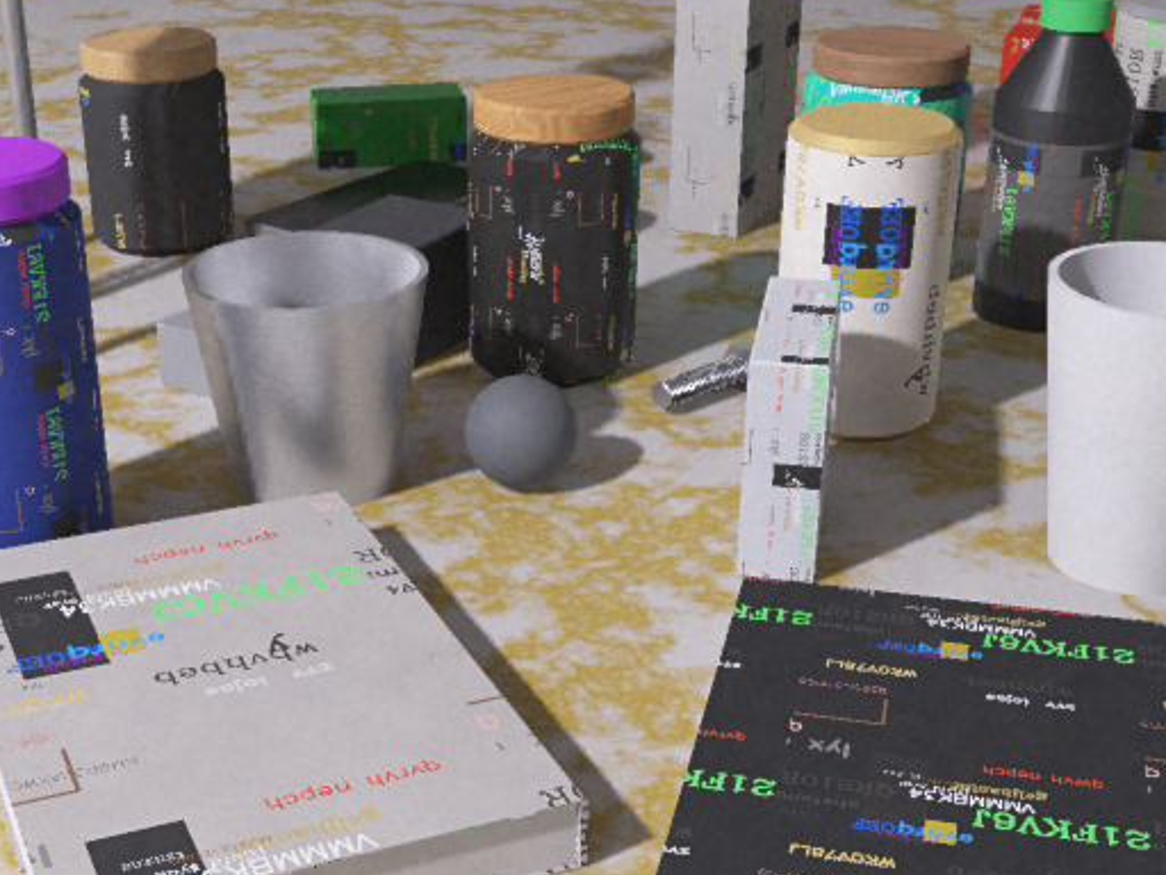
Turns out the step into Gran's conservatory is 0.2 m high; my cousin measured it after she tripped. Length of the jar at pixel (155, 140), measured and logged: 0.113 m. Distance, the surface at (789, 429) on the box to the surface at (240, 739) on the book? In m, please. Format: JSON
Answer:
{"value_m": 0.217}
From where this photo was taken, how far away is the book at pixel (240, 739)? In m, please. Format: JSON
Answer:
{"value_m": 0.526}
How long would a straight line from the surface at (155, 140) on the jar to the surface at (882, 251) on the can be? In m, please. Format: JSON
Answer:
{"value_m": 0.395}
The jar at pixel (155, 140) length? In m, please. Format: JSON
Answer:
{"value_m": 0.113}
